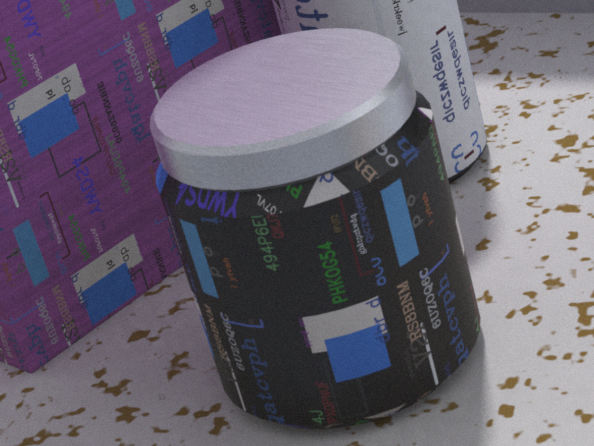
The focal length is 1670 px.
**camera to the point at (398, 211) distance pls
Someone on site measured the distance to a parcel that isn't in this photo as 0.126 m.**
0.479 m.

